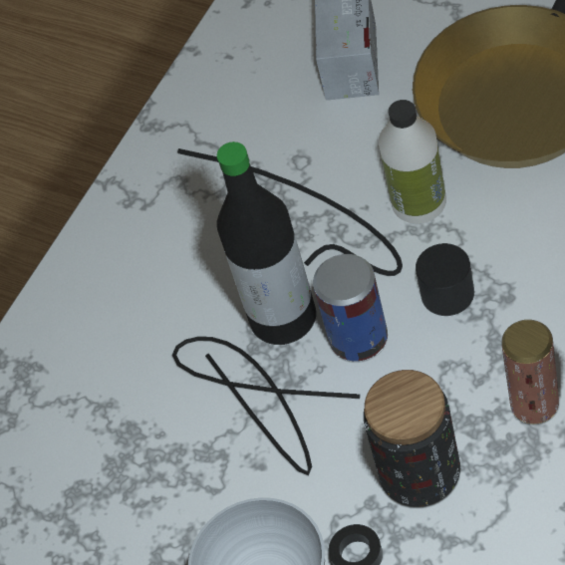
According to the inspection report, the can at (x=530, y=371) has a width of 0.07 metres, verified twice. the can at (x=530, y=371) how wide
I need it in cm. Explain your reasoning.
Physical size = 7.0 cm (given)
There's nothing to calculate: the width is 7.0 cm.
